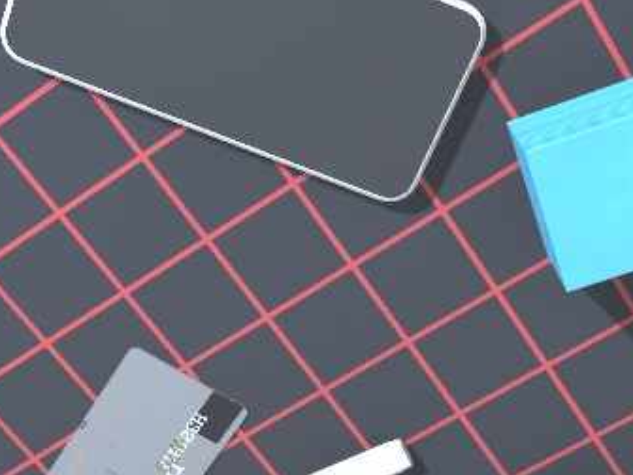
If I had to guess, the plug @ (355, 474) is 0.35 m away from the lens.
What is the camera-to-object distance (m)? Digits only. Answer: 0.421
